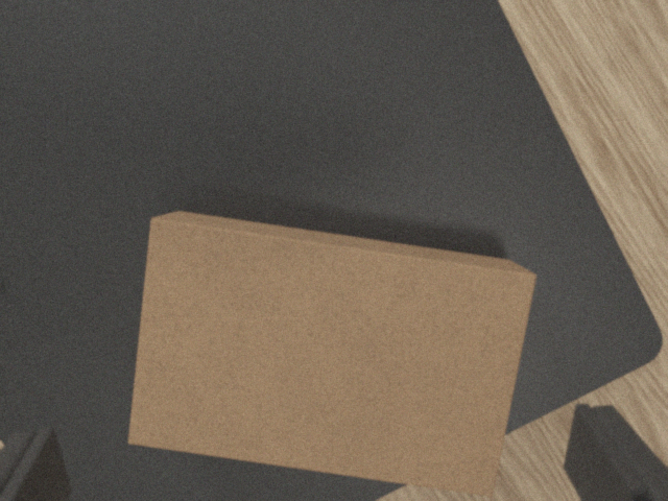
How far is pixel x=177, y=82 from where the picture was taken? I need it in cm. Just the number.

28

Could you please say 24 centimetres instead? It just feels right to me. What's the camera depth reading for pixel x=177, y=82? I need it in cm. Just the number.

28

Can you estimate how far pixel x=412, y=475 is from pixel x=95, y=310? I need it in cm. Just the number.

17.4

